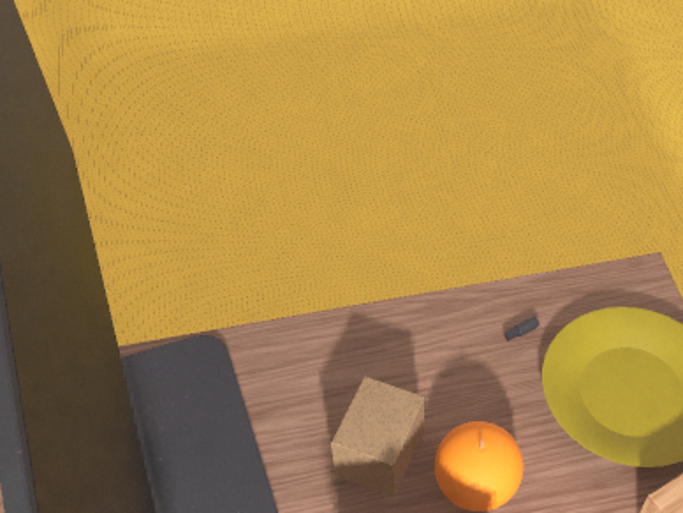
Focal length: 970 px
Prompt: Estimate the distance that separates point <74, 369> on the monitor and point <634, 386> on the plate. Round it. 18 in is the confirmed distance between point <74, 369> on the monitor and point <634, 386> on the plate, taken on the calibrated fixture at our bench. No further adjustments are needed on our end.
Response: Straight line: 18 in.

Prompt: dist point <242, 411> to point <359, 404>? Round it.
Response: Straight line: 4 in.

